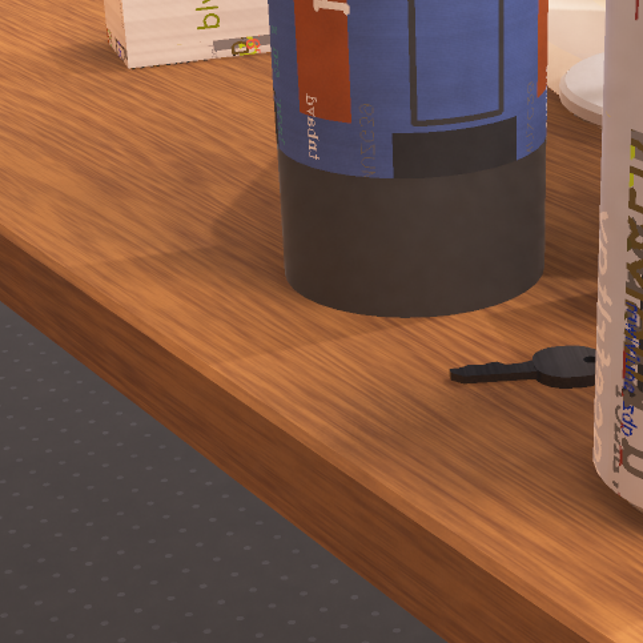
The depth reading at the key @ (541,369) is 43 centimeters.
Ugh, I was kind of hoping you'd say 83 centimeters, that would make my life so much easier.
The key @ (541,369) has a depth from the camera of 43 centimeters.
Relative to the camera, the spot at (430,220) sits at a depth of 46 centimeters.
